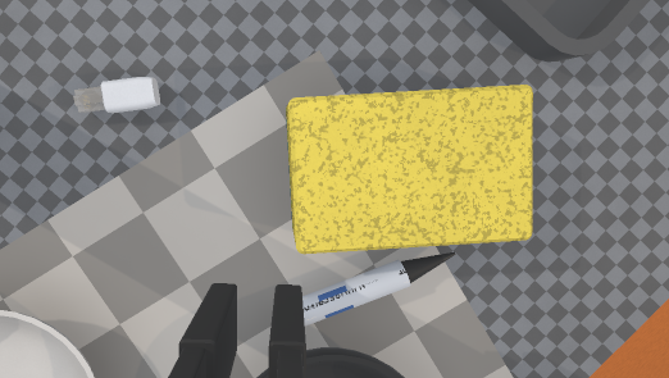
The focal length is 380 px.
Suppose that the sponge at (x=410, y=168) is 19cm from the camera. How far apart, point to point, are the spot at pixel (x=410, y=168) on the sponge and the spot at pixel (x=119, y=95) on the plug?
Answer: 15.7cm
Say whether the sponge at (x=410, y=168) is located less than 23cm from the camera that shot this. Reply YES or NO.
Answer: YES
